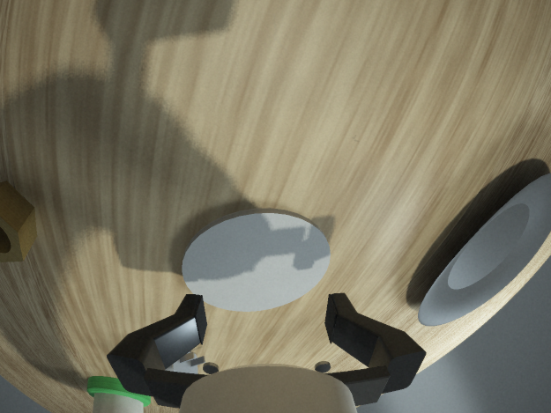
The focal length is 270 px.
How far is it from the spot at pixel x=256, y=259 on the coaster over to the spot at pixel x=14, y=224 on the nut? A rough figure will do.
13 cm

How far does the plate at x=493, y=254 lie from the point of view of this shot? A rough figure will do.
22 cm

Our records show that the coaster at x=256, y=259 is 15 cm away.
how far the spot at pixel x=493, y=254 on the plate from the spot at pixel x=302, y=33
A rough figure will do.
28 cm

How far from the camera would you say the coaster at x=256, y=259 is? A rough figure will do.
15 cm

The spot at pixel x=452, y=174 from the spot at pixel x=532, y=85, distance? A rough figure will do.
9 cm

